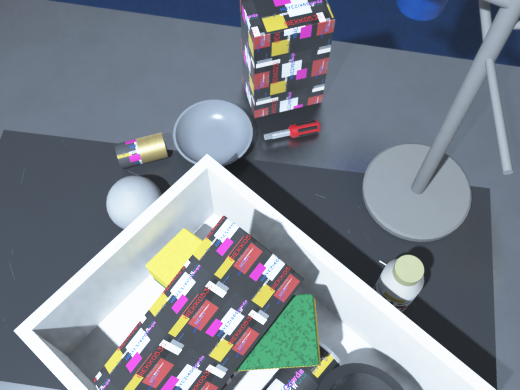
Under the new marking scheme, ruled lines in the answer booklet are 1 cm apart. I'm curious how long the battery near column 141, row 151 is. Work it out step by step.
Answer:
Distance from the camera ≈ 76.4 cm
Opposite edges: (117, 157), (165, 144)
Apparent size = sqrt((165 - 117)^2 + (157 - 144)^2) = 50 px
Focal length ≈ 610 px
Physical size = distance from the camera * apparent size / focal length = 76.4 * 50 / 610 = 6.3 cm
